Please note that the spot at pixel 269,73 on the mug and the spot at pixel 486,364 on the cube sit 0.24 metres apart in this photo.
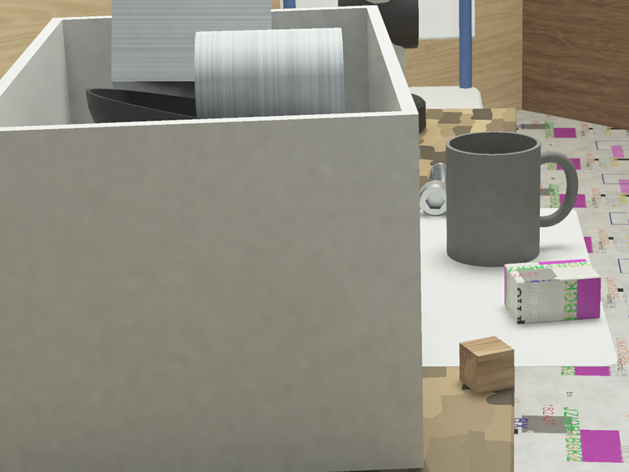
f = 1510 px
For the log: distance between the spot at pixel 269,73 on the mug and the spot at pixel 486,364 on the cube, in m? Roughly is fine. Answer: 0.24 metres
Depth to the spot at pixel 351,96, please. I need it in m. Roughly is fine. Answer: around 1.21 metres
